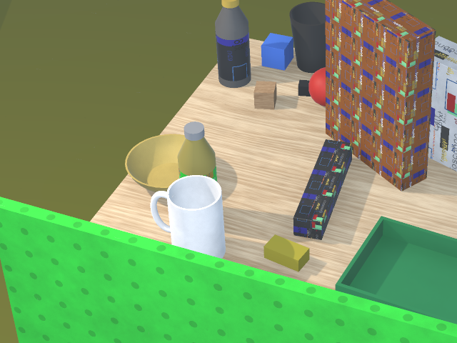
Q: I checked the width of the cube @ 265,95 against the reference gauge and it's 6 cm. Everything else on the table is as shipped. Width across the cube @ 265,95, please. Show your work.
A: Real span ≈ 6.0 cm, as given
No estimate is needed, so the answer is 6.0 cm.
